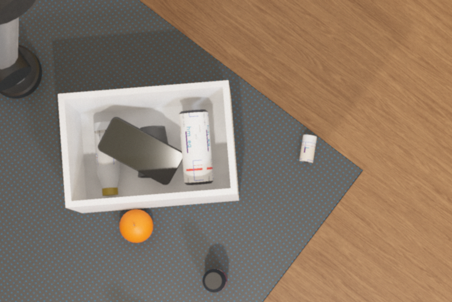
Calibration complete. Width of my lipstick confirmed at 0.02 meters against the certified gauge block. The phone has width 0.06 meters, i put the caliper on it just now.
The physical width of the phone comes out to 0.06 meters.
